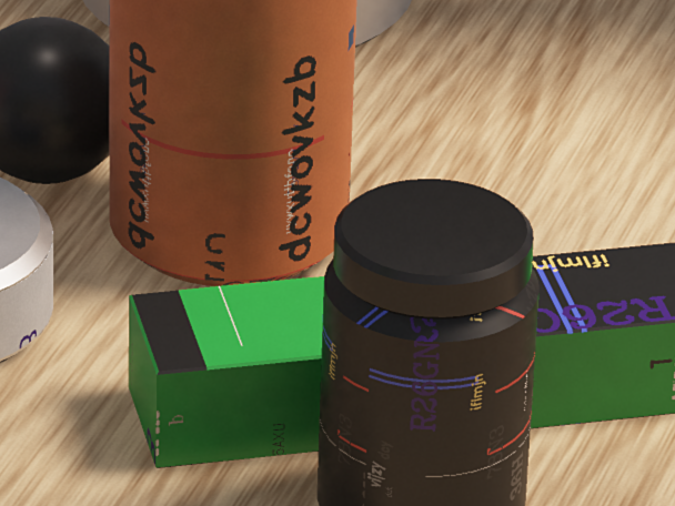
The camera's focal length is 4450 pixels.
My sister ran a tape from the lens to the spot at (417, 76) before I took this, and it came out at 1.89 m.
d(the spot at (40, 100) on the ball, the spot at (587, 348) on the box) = 0.26 m
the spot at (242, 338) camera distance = 1.63 m
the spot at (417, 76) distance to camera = 1.89 m
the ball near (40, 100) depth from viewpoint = 1.76 m
